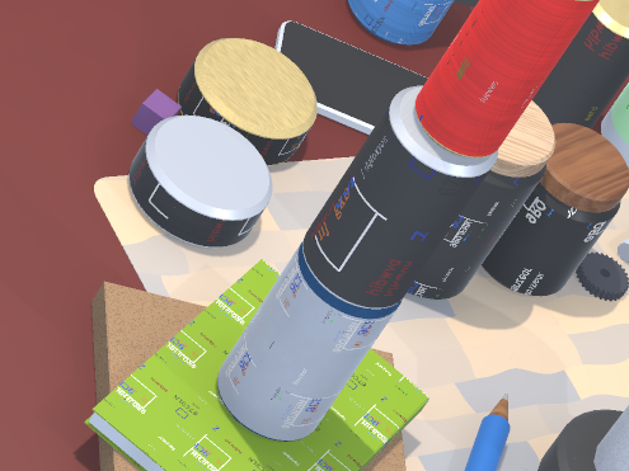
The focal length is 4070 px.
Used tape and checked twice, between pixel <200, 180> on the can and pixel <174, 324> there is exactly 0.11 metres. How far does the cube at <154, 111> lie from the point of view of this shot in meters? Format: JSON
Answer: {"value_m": 2.45}
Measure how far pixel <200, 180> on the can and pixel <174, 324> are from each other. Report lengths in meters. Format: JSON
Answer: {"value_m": 0.11}
